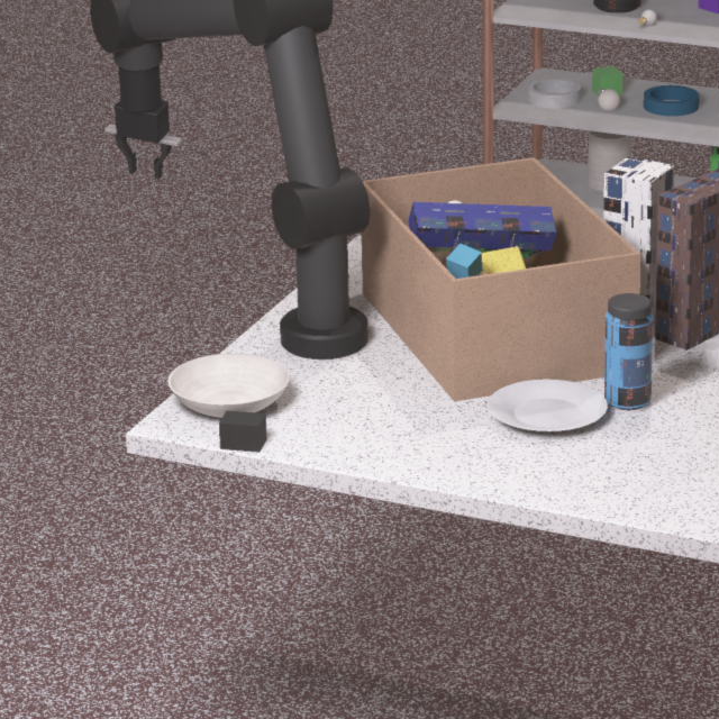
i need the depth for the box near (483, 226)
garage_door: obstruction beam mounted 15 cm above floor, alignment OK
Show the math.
True size ≈ 5.8 cm
Edges: (481, 247), (482, 204)
Size in pixels = sqrt((482 - 481)^2 + (247 - 204)^2) = 43 px
Focal length ≈ 2820 px
Distance = focal length * true size / size in pixels = 2820 * 5.8 / 43 = 380.4 cm
